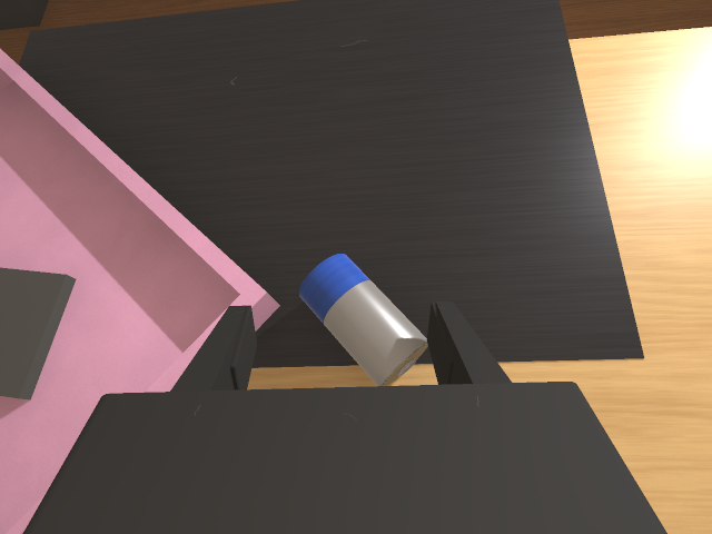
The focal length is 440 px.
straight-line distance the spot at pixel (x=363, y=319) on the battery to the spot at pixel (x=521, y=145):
119 millimeters
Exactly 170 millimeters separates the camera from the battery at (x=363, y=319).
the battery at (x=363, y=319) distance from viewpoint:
170 millimeters
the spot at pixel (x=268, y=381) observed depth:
193 millimeters
